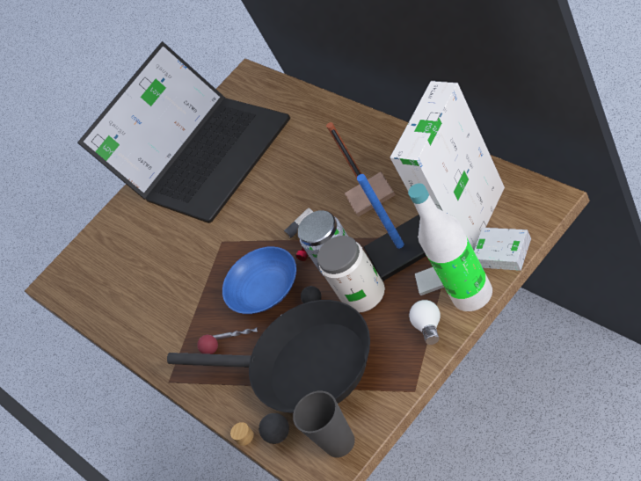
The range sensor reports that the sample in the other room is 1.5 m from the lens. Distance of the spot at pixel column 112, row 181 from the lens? 3.95 m
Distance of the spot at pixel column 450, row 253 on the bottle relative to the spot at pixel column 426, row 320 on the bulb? 0.15 m
